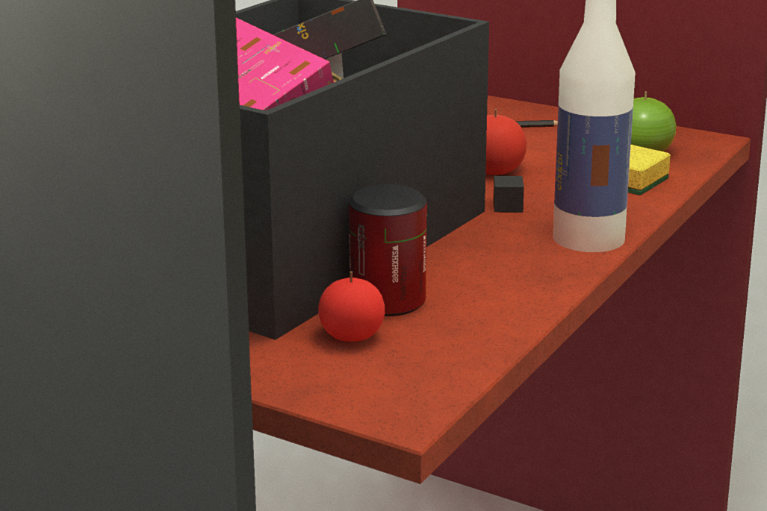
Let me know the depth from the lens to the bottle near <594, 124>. about 1.45 m
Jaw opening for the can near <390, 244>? about 0.07 m
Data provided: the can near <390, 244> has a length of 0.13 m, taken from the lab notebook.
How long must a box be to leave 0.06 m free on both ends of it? 0.25 m
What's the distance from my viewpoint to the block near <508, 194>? about 1.65 m
